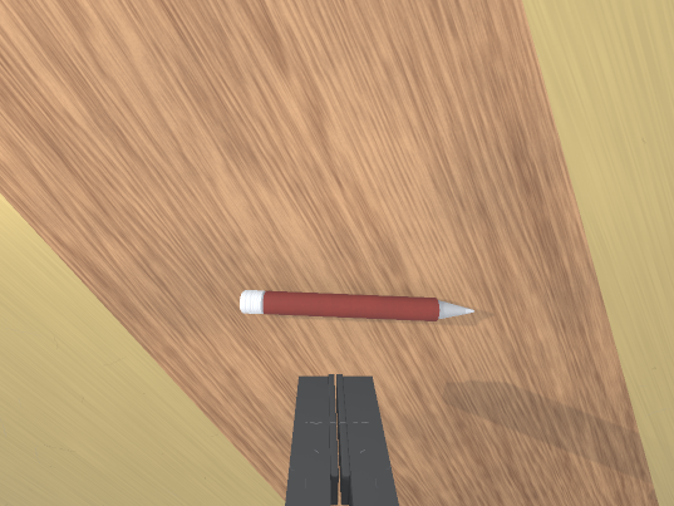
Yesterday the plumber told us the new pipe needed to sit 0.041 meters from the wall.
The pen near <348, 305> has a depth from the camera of 0.132 meters.
